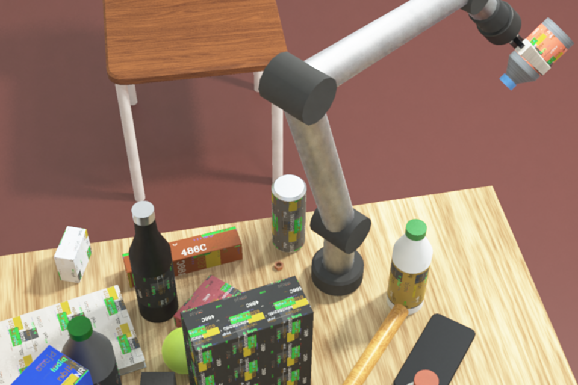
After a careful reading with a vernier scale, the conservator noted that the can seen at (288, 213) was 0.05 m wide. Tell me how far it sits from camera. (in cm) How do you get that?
True span ≈ 5.0 cm (given)
Edges: (271, 213), (305, 213)
Span in the image = 305 - 271 = 34 px
Focal length ≈ 1000 px
Depth = focal length · true span / span in the image = 1000 · 5.0 / 34 = 147.1 cm
